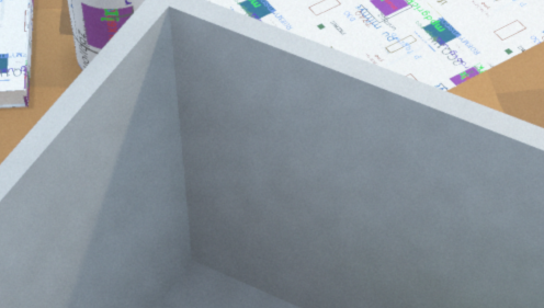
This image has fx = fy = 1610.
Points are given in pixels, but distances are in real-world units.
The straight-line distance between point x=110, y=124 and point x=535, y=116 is 14 inches.
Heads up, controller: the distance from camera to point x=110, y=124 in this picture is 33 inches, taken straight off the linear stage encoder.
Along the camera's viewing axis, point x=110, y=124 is 33 inches out.
